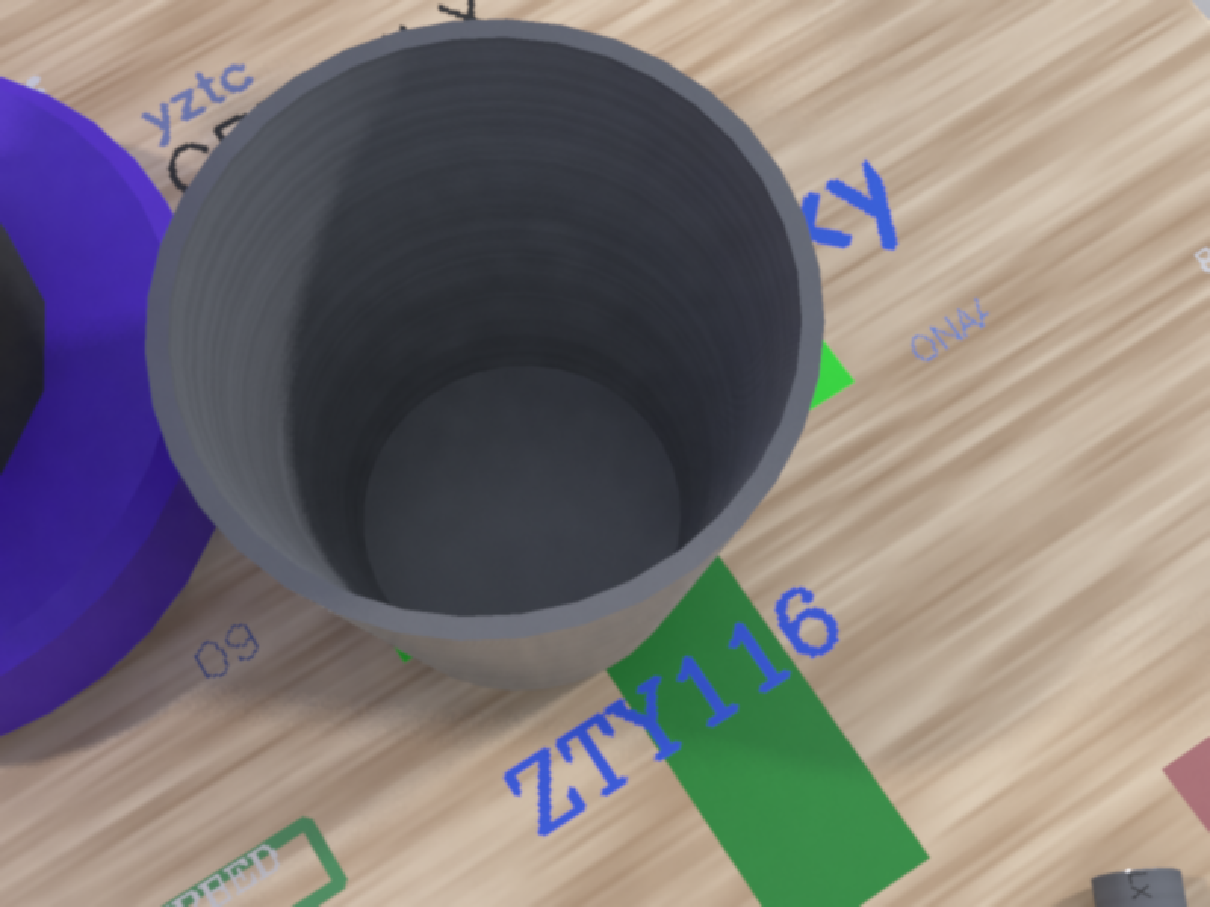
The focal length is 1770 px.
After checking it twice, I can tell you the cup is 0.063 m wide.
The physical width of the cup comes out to 0.063 m.
